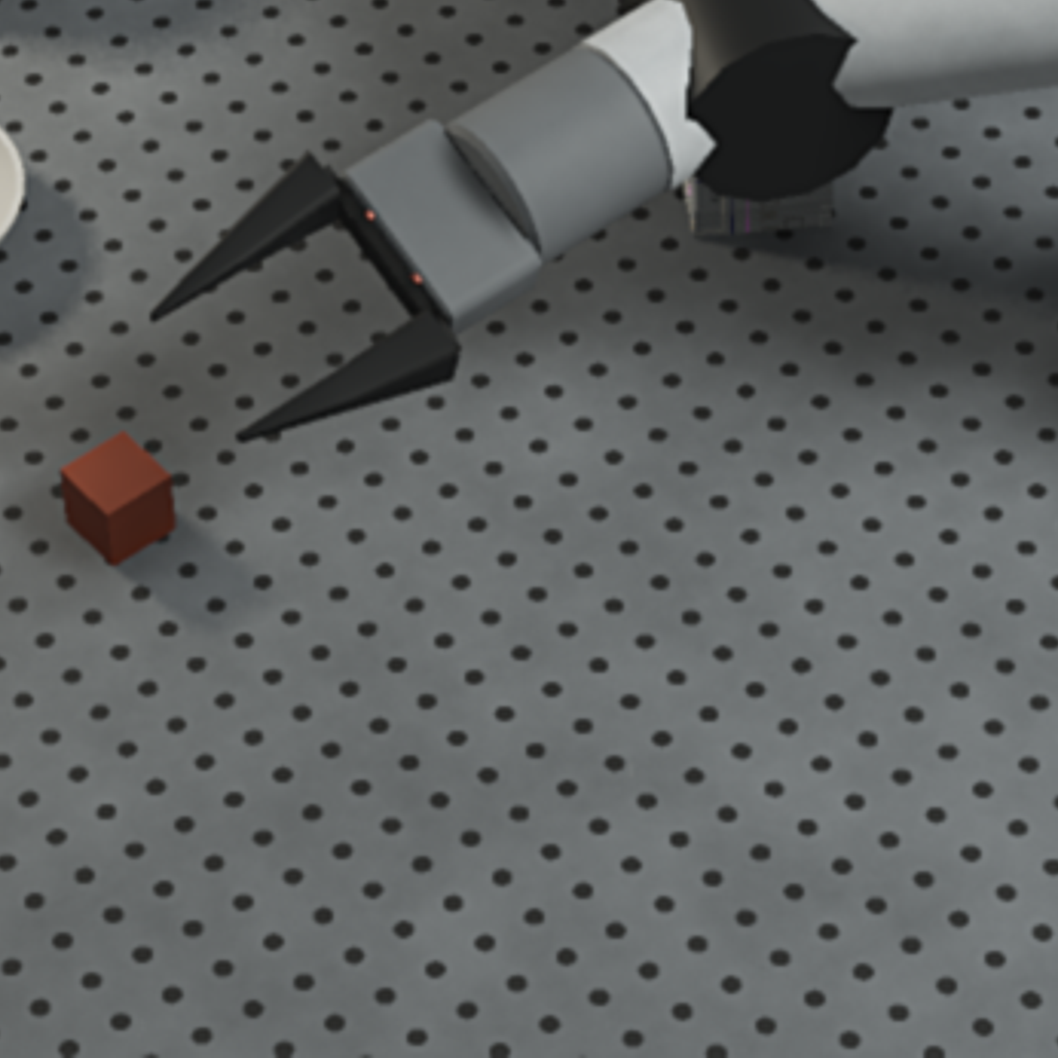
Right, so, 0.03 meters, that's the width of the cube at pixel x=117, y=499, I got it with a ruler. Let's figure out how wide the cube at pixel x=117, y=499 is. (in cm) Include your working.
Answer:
True span ≈ 3.0 cm (as stated)
So the width is 3.0 cm.
